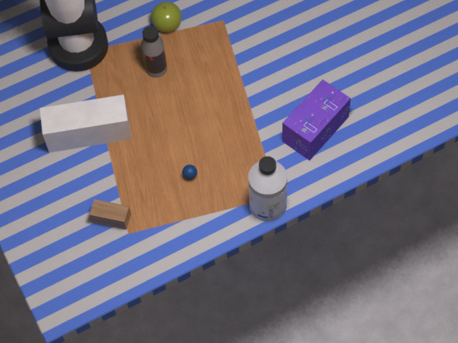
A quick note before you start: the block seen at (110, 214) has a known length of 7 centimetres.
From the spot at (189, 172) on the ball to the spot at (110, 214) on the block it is 16 centimetres.
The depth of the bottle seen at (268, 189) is 194 centimetres.
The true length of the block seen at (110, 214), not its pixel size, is 7 centimetres.
